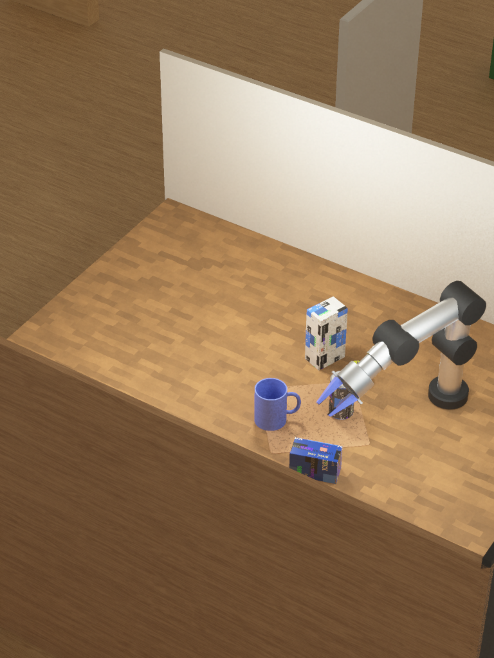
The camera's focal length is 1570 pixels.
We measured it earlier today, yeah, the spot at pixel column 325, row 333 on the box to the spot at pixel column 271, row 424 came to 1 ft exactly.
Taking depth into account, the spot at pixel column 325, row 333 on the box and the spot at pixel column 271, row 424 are 1 ft apart.
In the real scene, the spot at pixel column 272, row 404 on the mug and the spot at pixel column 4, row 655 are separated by 4 ft, point to point.
